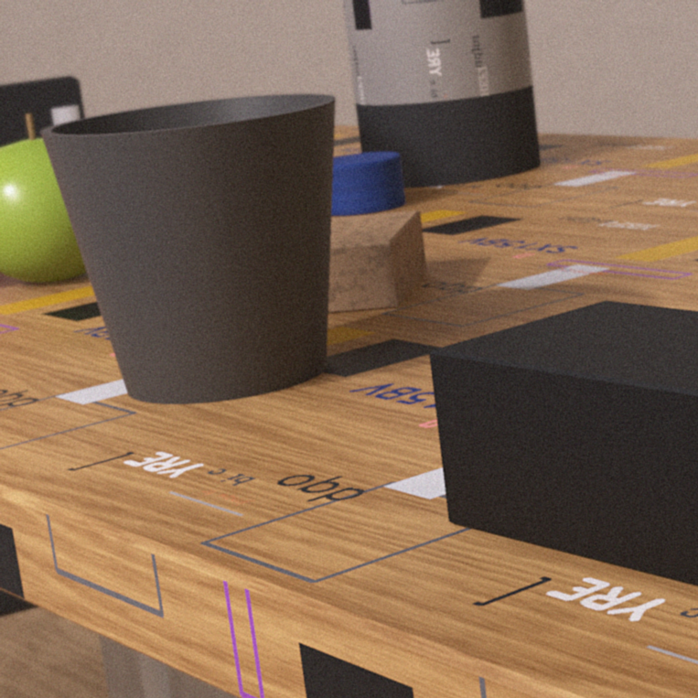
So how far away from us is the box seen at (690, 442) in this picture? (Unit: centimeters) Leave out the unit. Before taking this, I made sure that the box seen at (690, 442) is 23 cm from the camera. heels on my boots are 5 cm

23

